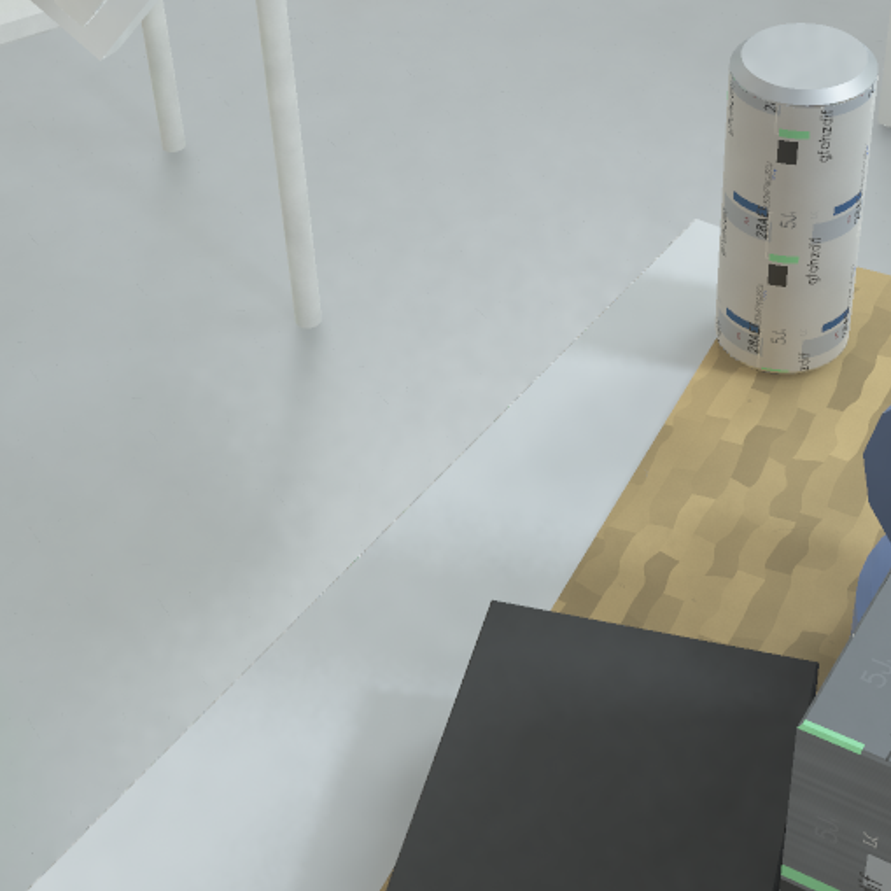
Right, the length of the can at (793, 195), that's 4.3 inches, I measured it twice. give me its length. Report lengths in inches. 4.3
